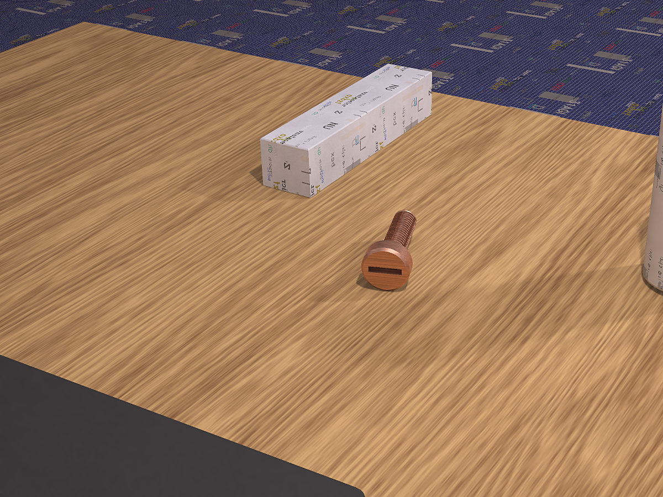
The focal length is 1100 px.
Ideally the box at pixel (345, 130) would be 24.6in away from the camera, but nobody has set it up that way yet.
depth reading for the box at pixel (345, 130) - 32in
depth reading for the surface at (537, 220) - 29.7in
